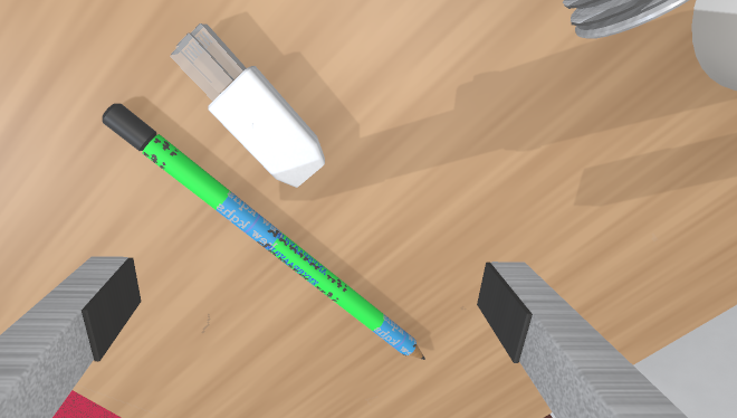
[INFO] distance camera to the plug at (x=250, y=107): 10 cm
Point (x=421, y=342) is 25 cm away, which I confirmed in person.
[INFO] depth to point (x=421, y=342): 25 cm
